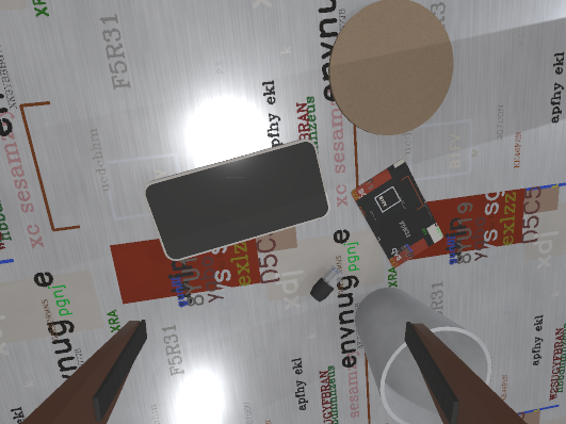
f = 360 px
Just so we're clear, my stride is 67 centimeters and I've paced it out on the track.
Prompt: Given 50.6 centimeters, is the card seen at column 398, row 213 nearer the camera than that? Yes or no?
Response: Yes.

